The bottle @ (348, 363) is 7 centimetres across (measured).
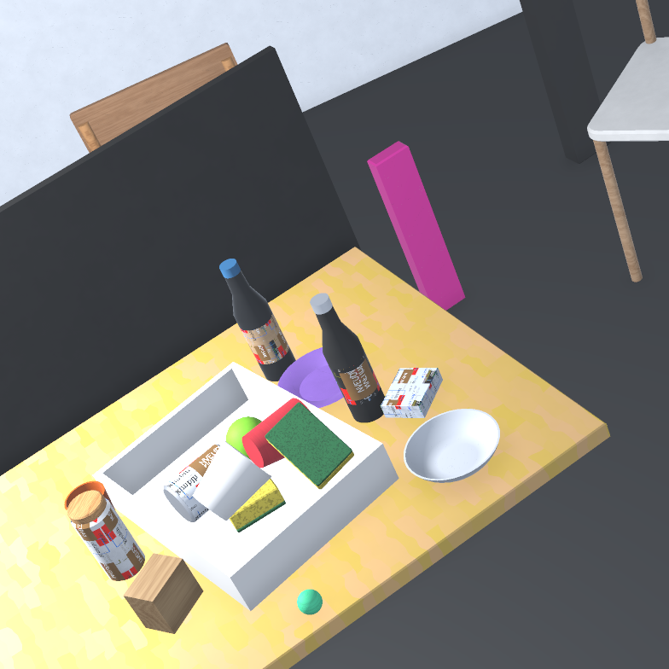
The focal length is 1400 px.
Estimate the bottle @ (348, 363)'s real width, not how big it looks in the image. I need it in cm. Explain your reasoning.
True size ≈ 7.0 cm (from the question)
No estimate is needed, so the answer is 7.0 cm.
